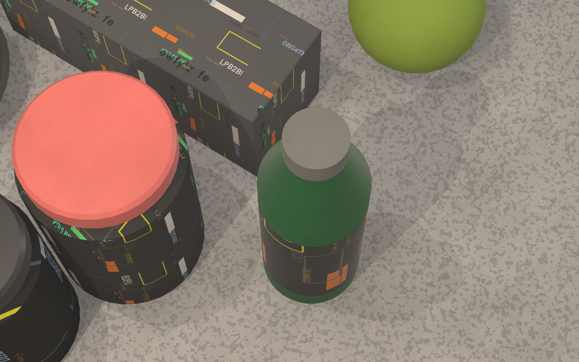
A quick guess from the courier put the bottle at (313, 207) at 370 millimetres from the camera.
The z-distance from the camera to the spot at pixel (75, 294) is 577 millimetres.
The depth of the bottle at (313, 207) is 475 millimetres.
